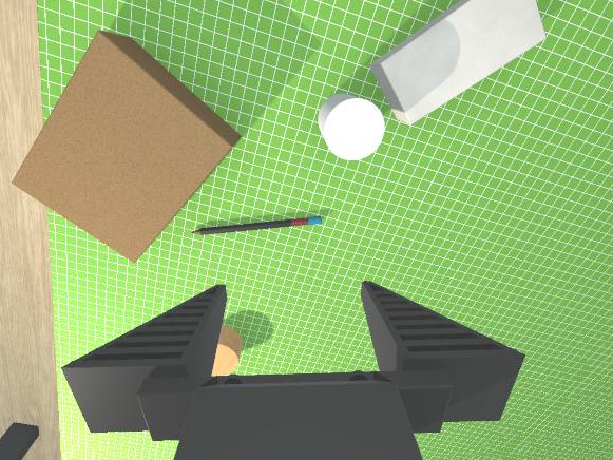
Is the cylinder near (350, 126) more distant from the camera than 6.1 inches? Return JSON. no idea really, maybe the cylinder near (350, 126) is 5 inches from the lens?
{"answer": true}
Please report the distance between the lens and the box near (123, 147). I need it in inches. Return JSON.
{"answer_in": 8.5}
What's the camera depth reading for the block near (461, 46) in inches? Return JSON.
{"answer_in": 8}
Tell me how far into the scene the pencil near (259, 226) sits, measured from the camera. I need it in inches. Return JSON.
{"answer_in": 11.3}
